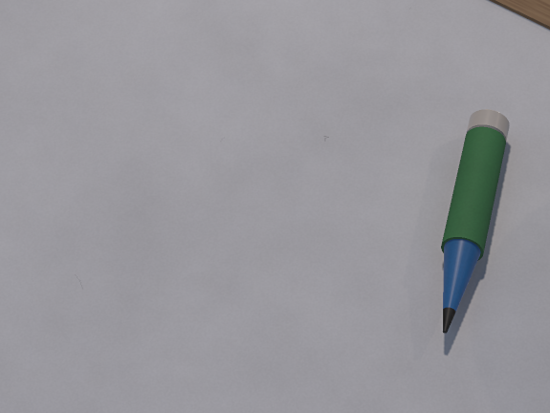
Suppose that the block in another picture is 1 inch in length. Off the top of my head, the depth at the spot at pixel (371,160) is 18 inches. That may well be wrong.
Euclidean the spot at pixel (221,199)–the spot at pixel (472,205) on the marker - 3 inches
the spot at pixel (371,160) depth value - 25 inches
